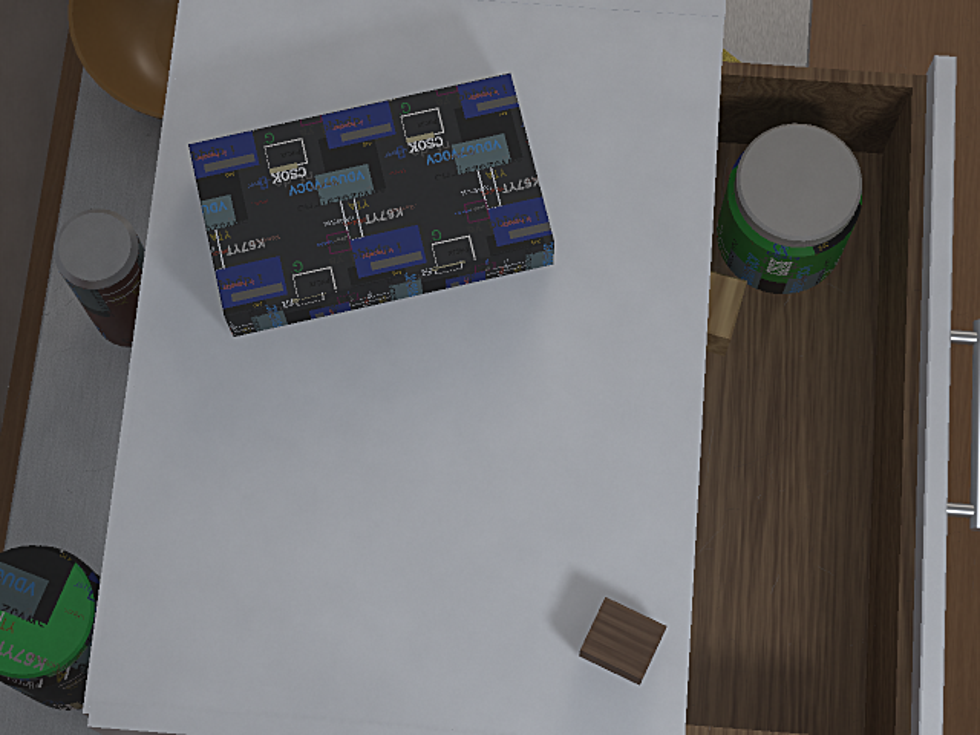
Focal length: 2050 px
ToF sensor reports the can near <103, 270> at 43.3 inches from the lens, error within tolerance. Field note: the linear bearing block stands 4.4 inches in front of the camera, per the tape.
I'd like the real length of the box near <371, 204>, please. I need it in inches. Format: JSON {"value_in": 5.9}
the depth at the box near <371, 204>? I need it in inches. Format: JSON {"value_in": 36.4}
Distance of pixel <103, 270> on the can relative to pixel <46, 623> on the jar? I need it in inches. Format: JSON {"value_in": 7.5}
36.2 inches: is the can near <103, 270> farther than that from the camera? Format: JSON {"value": true}
